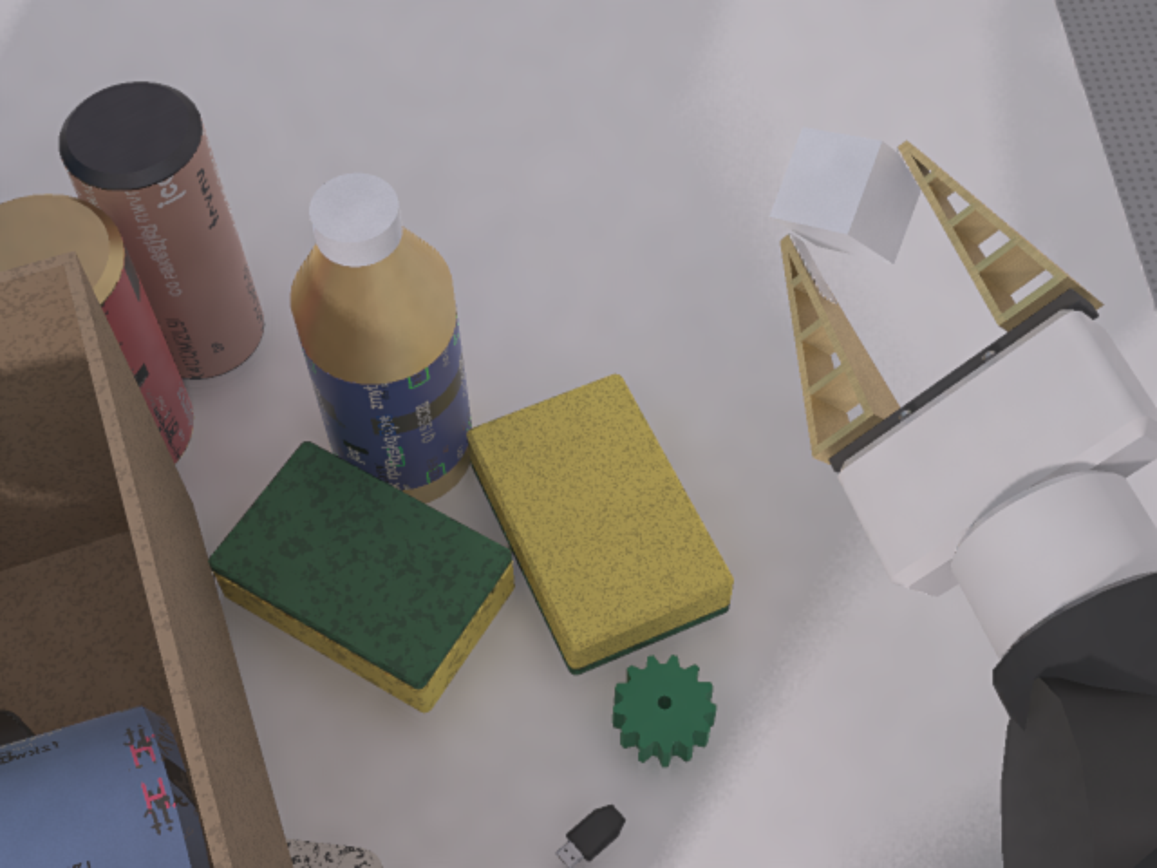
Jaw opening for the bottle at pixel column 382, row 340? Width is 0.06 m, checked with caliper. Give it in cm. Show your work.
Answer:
Actual span ~ 6.0 cm, as given
Answer: 6.0 cm
